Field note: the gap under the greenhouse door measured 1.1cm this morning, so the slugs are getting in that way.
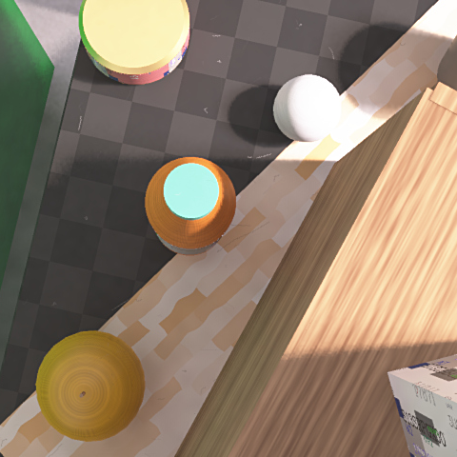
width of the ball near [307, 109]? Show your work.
Depth: about 50.8 cm
Endpoints: (273, 109), (340, 109)
Span in pixels = 340 - 273 = 67 px
Focal length: about 680 px
Actual span = depth * span in pixels / focal length = 50.8 * 67 / 680 = 5.0 cm
